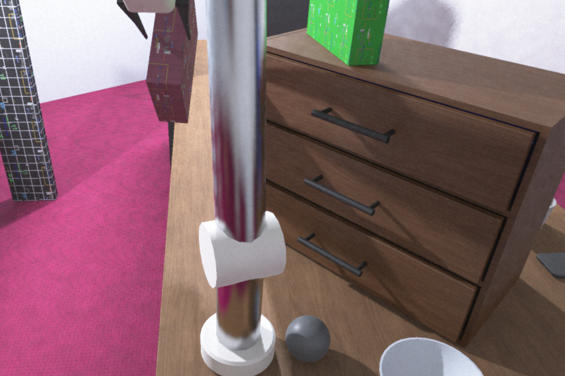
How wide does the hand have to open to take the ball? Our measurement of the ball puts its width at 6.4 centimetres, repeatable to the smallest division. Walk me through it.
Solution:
Physical span = 6.4 cm (your figure)
So the width is 6.4 cm.
